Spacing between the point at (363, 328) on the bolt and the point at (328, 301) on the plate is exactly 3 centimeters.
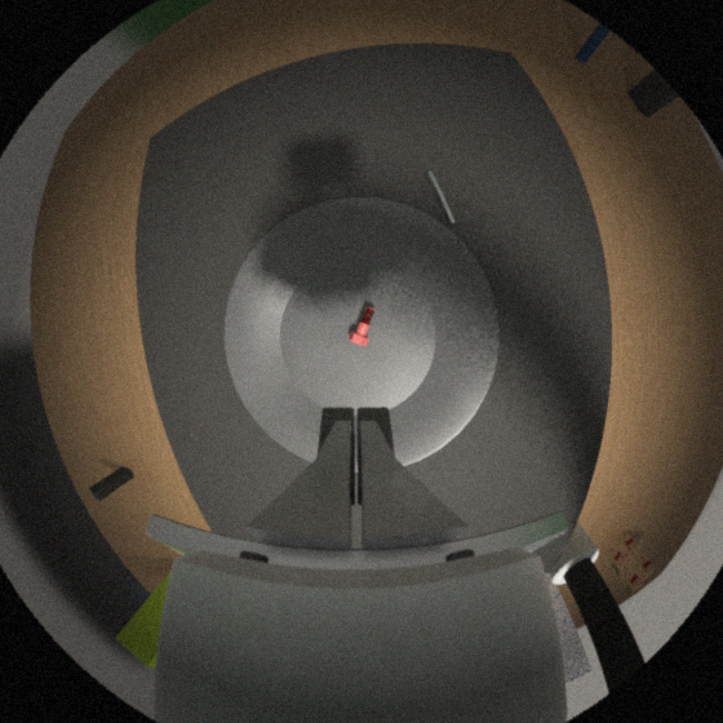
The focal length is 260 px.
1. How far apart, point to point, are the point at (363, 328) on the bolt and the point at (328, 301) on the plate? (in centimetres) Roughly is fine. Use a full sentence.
Measured in 3D, the distance from the point at (363, 328) on the bolt to the point at (328, 301) on the plate is 3 centimeters.
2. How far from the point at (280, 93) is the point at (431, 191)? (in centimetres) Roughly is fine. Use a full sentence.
The segment joining the point at (431, 191) and the point at (280, 93) has a length of 18 centimeters.
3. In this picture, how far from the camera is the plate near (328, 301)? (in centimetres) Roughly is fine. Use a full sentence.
The distance between the lens and the plate near (328, 301) is 16 centimeters.
